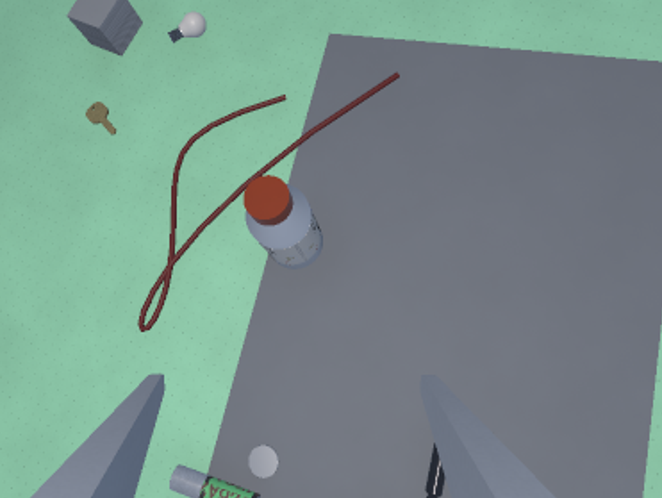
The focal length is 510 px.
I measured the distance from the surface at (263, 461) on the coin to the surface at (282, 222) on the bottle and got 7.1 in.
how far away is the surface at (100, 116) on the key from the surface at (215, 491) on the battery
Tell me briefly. 13.8 in
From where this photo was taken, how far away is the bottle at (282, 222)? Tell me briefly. The depth is 13 in.
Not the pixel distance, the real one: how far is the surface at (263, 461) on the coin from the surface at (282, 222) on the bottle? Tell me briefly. 7.1 in, going by the figure you gave.
